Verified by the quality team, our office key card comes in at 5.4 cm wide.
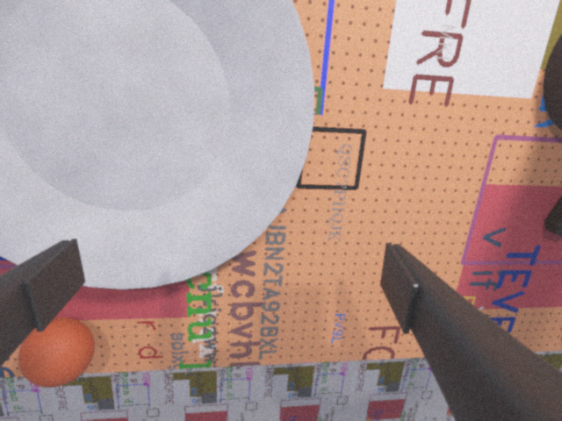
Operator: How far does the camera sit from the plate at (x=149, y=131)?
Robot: 21.5 cm or so.
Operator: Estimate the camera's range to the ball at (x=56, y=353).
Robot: Around 22.1 cm.
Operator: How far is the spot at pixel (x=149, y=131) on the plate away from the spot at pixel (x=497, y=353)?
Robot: Around 20.1 cm.
